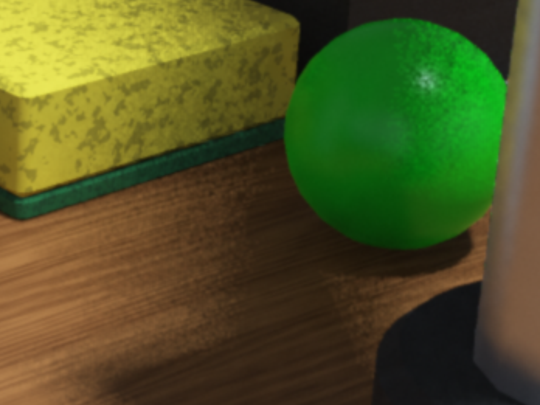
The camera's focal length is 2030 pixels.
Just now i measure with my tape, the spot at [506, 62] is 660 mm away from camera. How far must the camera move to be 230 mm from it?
430 mm.

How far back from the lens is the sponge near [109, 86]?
543 mm.

